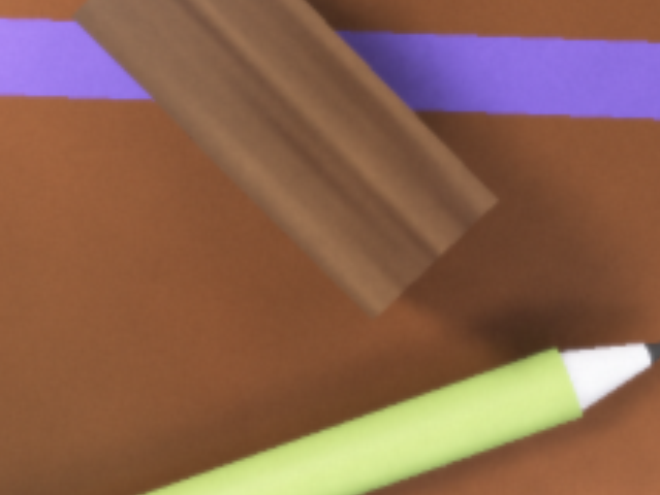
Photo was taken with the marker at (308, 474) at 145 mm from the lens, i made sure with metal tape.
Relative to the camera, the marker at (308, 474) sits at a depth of 145 mm.
